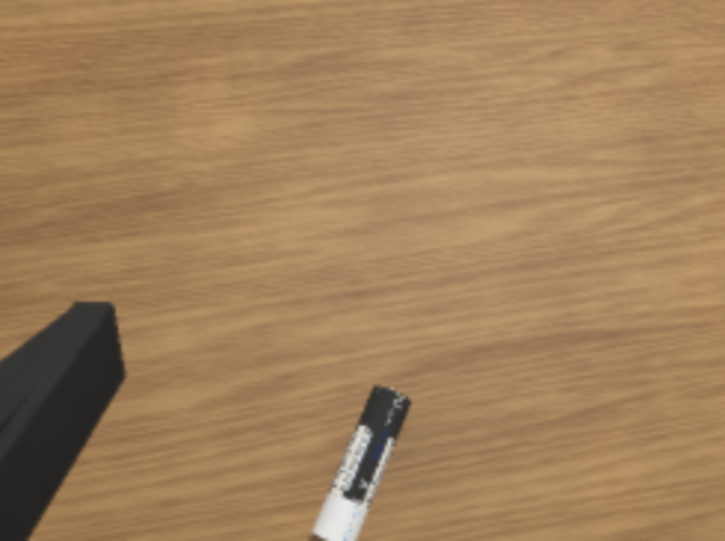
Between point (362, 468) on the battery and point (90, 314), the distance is 23.9 centimetres.
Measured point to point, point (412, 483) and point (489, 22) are 24.4 centimetres apart.
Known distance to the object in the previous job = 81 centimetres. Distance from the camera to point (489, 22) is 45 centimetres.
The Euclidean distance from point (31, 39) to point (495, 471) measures 31.8 centimetres.
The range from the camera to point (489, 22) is 45 centimetres.
